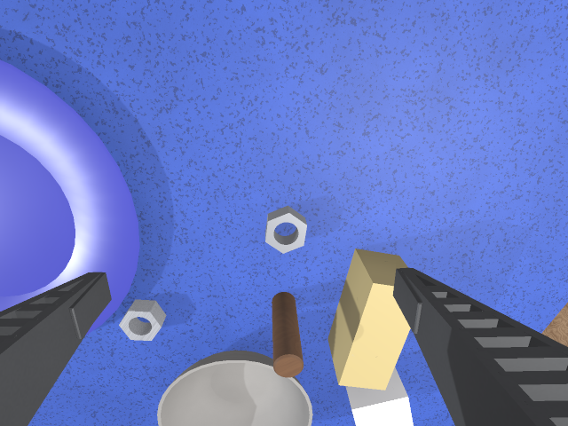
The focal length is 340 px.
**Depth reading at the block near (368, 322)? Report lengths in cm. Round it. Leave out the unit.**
27

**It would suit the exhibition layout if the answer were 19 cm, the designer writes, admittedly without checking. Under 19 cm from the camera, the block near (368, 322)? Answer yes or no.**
no

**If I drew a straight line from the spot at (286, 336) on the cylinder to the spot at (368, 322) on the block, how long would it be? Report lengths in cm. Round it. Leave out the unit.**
7

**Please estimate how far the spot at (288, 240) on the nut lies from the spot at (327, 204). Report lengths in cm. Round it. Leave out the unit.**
4

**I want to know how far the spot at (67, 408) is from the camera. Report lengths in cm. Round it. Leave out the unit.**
36

